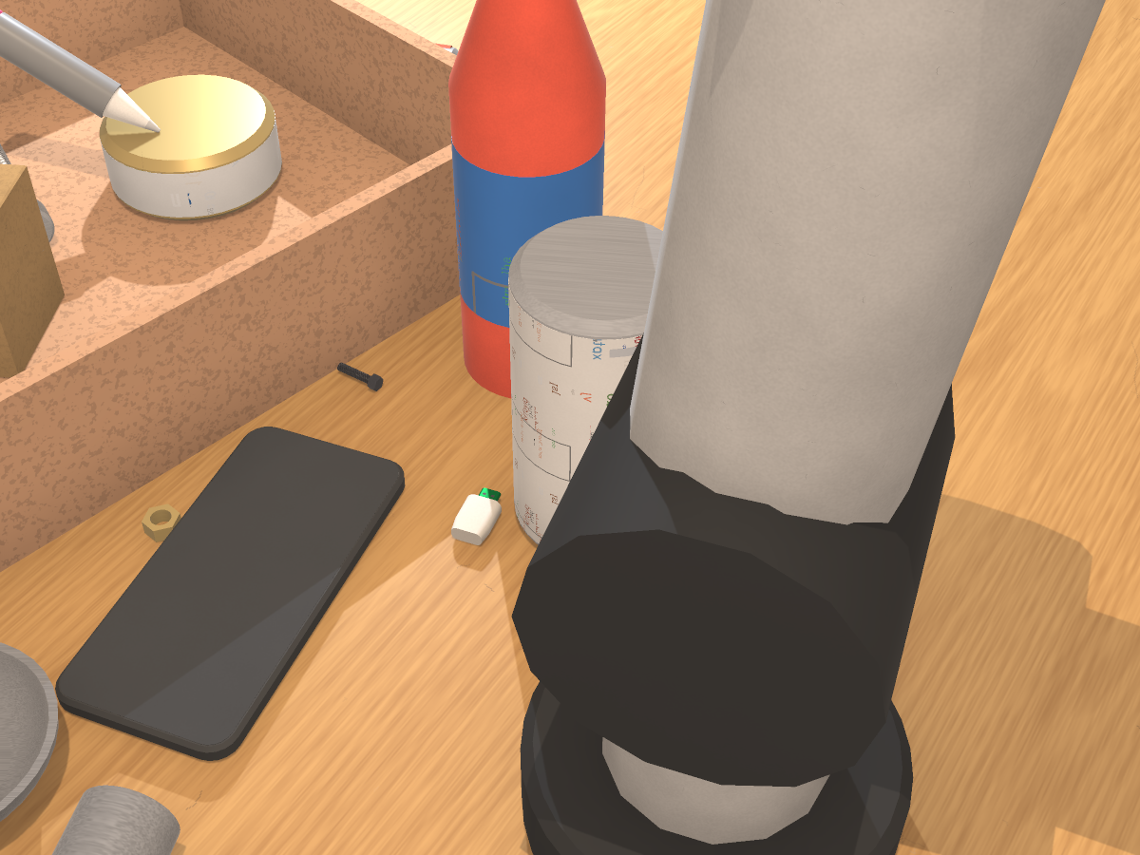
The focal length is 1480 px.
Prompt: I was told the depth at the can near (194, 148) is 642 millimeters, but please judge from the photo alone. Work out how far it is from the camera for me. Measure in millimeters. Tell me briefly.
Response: I'd estimate 705 millimeters.

